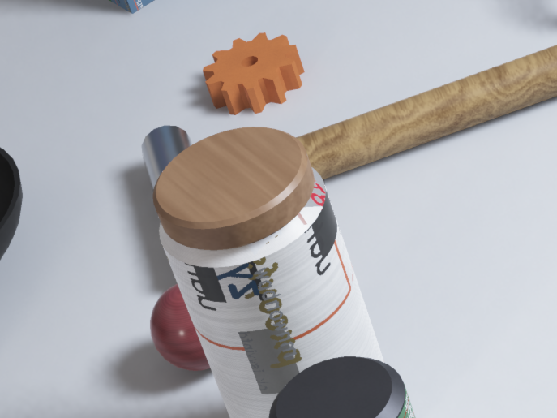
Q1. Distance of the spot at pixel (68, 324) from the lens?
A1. 122.3 cm

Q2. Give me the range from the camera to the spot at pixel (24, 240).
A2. 129.1 cm

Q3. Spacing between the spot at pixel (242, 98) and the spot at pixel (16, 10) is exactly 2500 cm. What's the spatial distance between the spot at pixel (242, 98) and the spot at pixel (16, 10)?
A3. It looks closer to 21.7 cm, so I'd double-check that 2500 cm.

